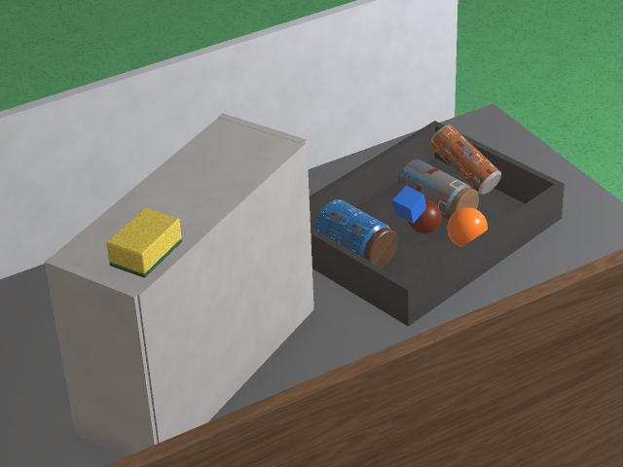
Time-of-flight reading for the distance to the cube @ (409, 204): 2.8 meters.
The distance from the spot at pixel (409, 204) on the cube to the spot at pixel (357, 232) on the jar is 0.12 meters.
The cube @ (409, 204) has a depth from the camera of 2.8 meters.
